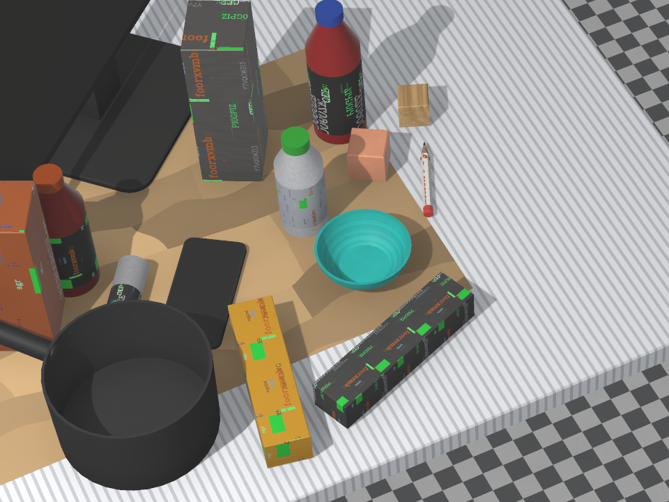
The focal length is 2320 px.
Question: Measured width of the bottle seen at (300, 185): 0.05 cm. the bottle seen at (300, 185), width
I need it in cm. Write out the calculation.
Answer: 0.05 cm can't be right, so I'll go by the picture.
Depth ~ 245.5 cm
Opposite edges: (276, 185), (324, 178)
Apparent span = sqrt((324 - 276)**2 + (185 - 178)**2) = 49 px
Actual span = depth * apparent span / focal length = 245.5 * 49 / 2320 = 5.2 cm
